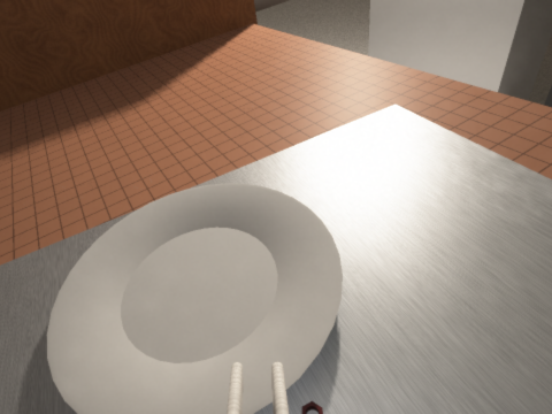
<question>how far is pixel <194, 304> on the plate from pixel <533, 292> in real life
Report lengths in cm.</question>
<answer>19.5 cm</answer>
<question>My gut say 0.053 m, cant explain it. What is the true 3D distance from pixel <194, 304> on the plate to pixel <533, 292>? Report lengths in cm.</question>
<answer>19.5 cm</answer>
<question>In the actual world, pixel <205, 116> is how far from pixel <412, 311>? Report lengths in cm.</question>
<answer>32.7 cm</answer>
